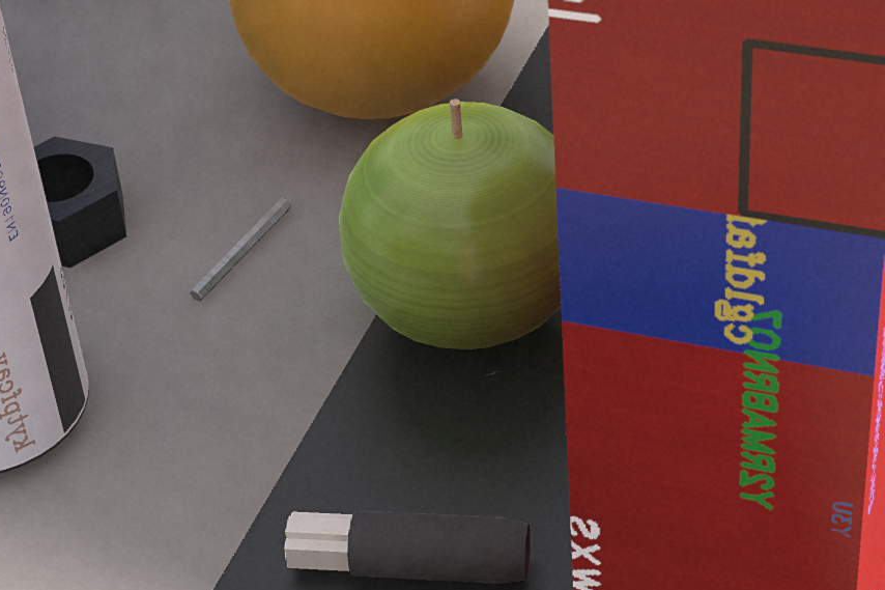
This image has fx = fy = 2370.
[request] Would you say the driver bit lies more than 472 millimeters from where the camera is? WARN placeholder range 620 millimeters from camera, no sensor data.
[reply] Yes
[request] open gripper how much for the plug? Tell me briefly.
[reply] My estimate is 15 millimeters.
